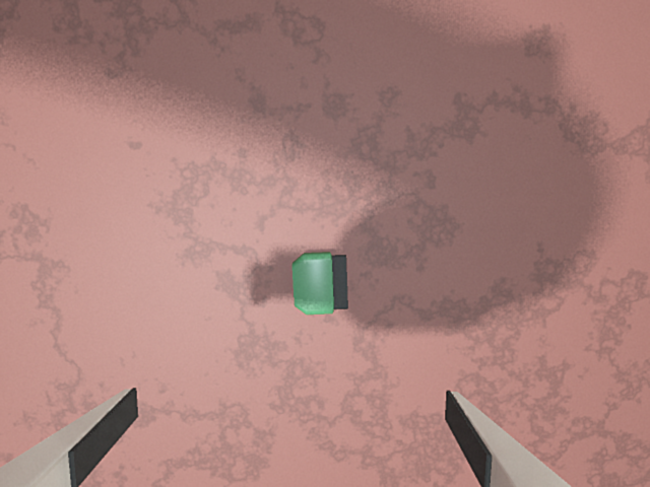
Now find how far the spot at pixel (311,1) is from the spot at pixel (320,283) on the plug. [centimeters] Around 13.8 cm.
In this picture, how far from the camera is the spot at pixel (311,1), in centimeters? I'd estimate 17.3 cm.
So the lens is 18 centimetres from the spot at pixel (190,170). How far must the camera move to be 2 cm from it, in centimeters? That would be 16 cm.
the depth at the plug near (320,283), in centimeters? The depth is 17.8 cm.
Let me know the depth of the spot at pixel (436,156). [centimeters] The camera is 18.1 cm from the spot at pixel (436,156).
